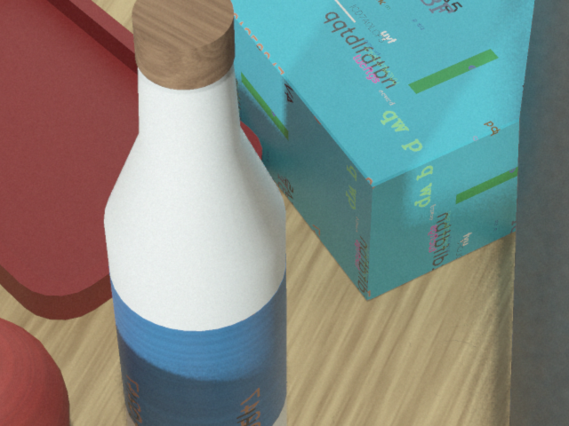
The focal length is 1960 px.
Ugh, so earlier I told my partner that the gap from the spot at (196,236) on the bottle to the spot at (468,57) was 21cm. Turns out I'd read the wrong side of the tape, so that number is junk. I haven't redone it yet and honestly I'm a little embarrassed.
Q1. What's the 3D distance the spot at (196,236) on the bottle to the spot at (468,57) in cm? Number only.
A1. 20.8

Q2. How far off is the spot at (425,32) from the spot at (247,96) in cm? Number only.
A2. 8.3

